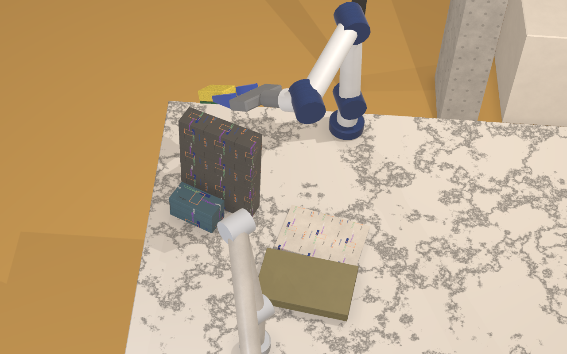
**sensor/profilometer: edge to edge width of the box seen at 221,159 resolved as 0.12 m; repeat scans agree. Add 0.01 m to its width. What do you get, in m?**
0.13 m

